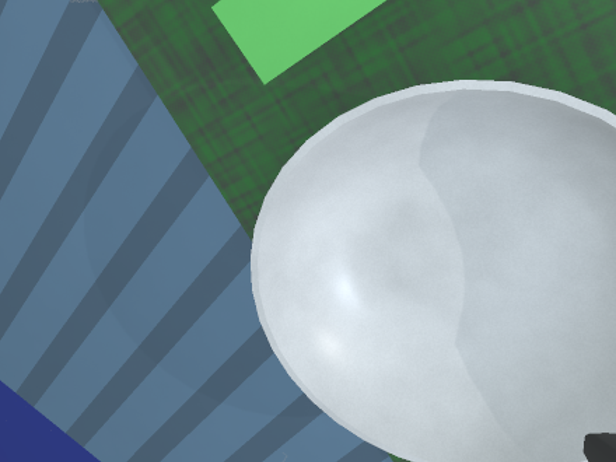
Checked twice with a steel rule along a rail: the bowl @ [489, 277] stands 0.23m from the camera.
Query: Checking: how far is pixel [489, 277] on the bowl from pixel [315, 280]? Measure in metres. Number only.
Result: 0.06
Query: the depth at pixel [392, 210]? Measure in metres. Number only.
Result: 0.228
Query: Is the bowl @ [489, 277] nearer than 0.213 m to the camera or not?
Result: No
